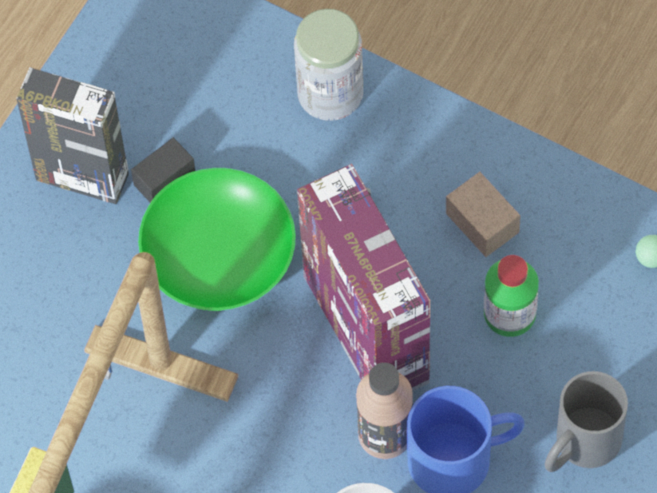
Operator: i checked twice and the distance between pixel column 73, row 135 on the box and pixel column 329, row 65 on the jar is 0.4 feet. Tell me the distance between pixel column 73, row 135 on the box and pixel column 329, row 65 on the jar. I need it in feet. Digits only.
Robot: 0.4
